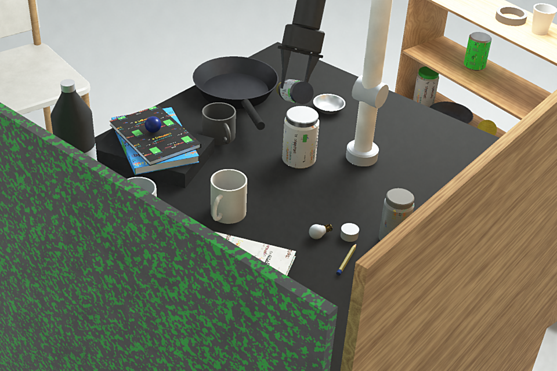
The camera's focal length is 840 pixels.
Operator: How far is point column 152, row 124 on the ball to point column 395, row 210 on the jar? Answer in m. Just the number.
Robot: 0.63
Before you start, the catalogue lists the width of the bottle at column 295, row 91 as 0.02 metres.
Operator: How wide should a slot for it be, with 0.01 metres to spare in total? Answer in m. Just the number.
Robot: 0.03
